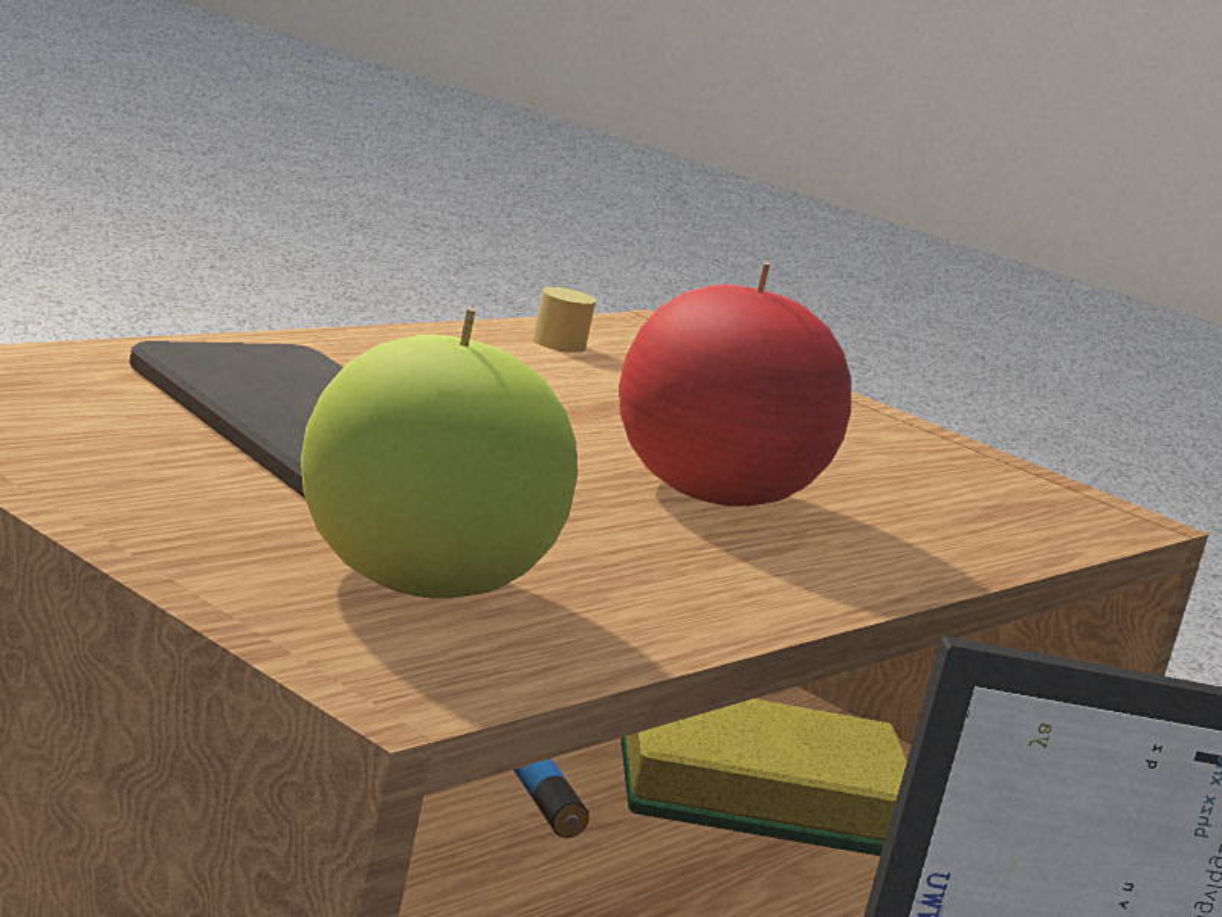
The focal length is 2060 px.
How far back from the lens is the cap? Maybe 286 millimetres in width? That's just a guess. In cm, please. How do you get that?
Physical span: about 2.2 cm
Edges: (538, 314), (589, 325)
Apparent span = sqrt((589 - 538)^2 + (325 - 314)^2) = 52 px
Distance from the camera = focal length * physical span / apparent span = 2060 * 2.2 / 52 = 87.2 cm
